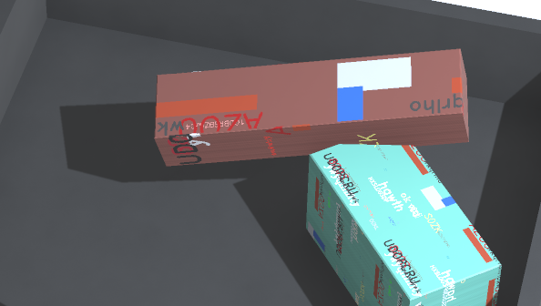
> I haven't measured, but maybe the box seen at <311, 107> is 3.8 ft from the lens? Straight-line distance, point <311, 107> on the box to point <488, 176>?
0.5 ft
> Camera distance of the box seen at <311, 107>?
5.1 ft
